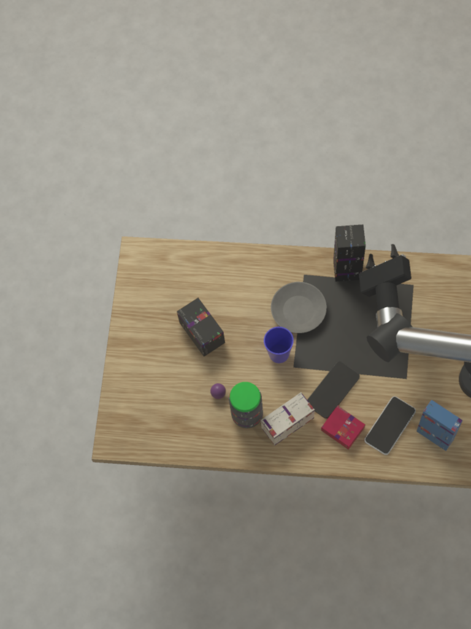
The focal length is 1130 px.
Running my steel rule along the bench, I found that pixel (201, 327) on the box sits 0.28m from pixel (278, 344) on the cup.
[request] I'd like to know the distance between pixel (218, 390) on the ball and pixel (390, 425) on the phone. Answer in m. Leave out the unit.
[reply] 0.59
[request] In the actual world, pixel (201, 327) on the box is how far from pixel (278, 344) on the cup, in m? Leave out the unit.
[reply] 0.28
